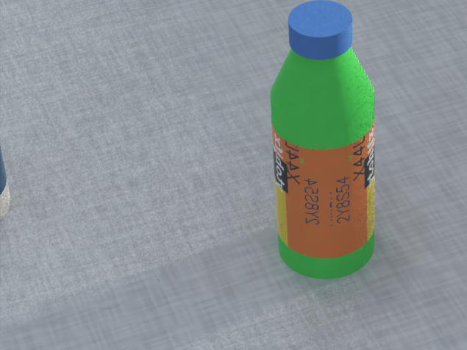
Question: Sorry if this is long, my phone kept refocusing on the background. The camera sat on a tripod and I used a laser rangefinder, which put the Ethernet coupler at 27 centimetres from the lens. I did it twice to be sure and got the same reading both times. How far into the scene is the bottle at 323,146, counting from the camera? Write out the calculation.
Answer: True size ≈ 5.0 cm
Edge pixels: (272, 139), (373, 139)
Size in pixels = 373 - 272 = 101 px
Focal length ≈ 1570 px
Depth = focal length · true size / size in pixels = 1570 · 5.0 / 101 = 77.7 cm
